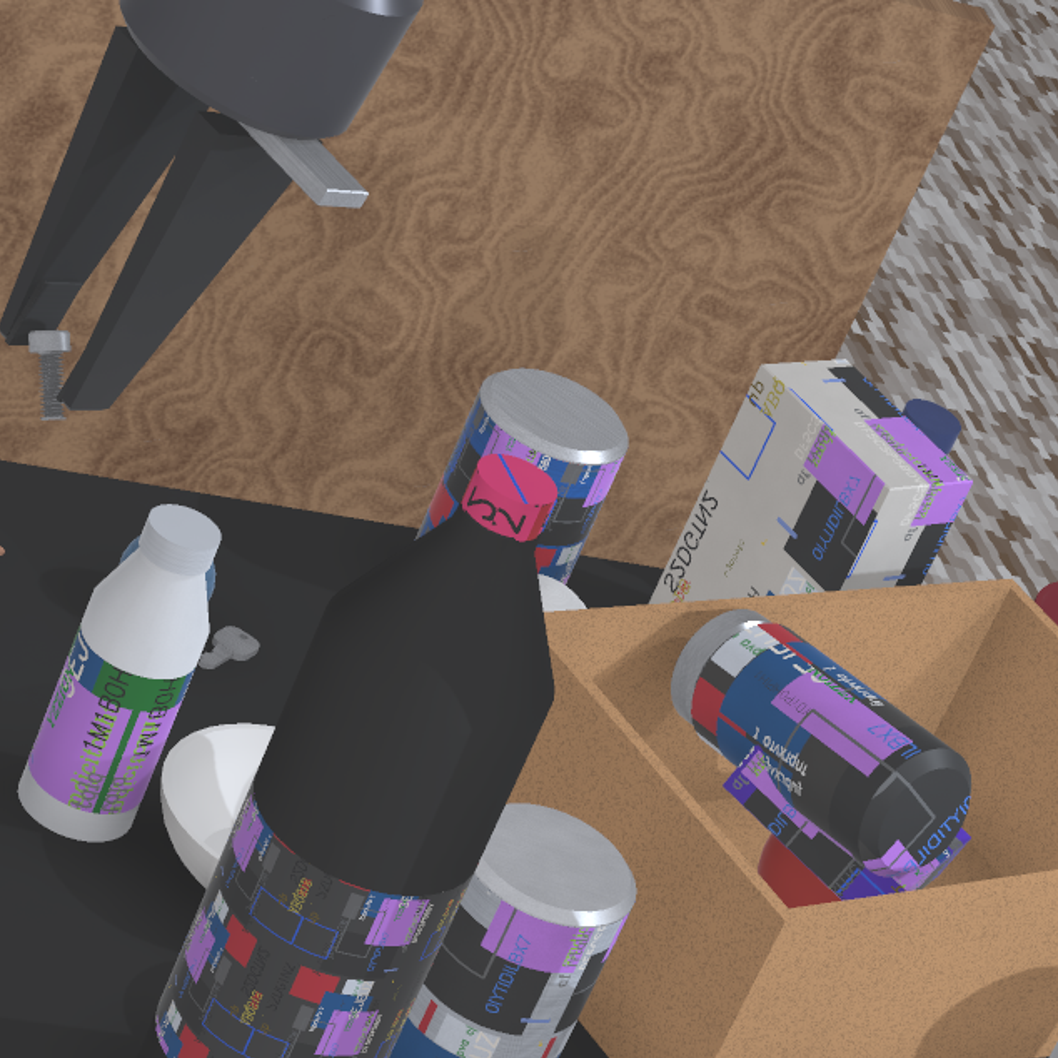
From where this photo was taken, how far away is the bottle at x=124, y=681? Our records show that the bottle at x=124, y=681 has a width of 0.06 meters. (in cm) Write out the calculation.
True span = 6.0 cm (your figure)
Opposite edges: (70, 649), (184, 695)
Span in the image = √((184 − 70)² + (695 − 649)²) = 123 px
Focal length ≈ 4130 px
Depth = focal length × true span ÷ span in the image = 4130 × 6.0 ÷ 123 = 201.5 cm
